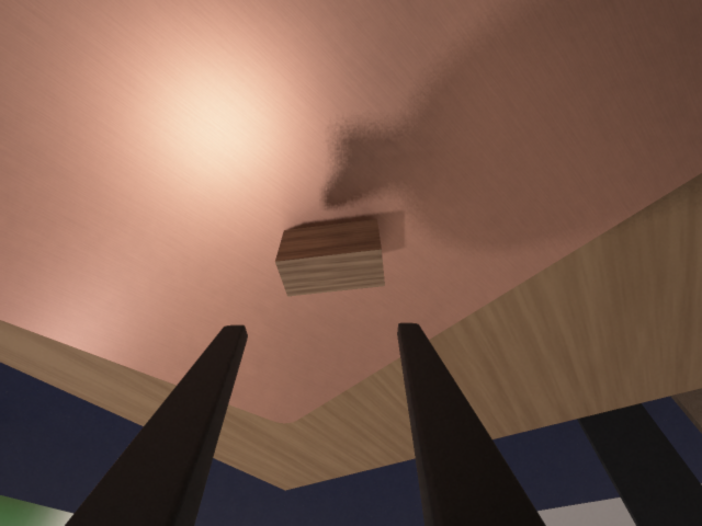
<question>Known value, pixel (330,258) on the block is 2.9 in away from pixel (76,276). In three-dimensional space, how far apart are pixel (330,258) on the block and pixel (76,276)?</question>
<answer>2.9 in</answer>
